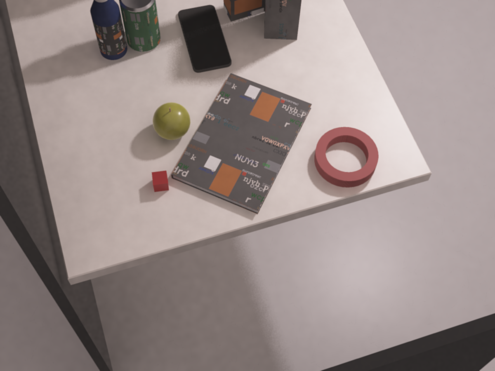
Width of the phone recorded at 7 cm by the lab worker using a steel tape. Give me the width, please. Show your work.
Actual size ≈ 7.0 cm (from the question)
Answer: 7.0 cm
